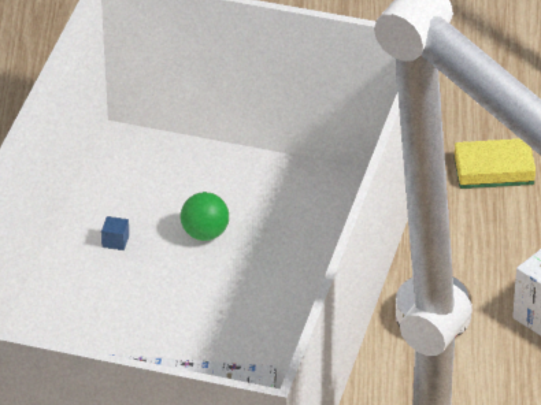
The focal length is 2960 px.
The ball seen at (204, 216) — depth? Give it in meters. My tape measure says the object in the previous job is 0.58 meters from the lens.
The depth of the ball seen at (204, 216) is 3.38 meters.
